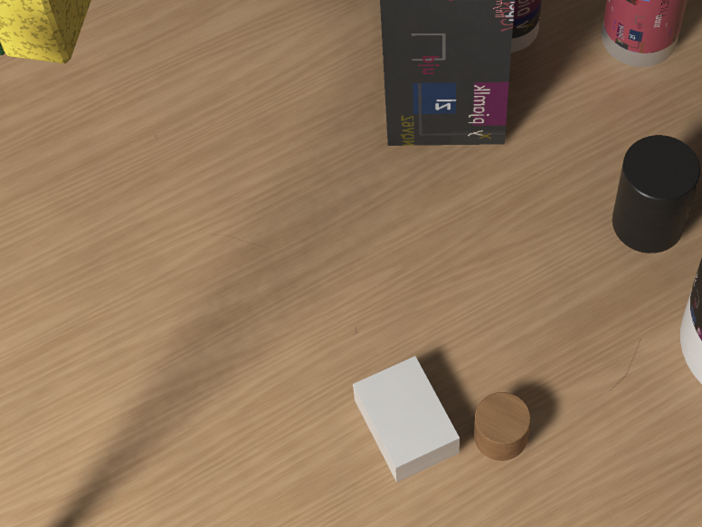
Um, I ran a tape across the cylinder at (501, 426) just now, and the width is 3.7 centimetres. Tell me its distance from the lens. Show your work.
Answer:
Real size = 3.7 cm, as given
Opposite edges: (475, 424), (528, 428)
Size in the image = sqrt((528 - 475)^2 + (428 - 424)^2) = 53 px
Focal length: about 1480 px
Distance from the camera = focal length * real size / size in the image = 1480 * 3.7 / 53 = 103.3 cm
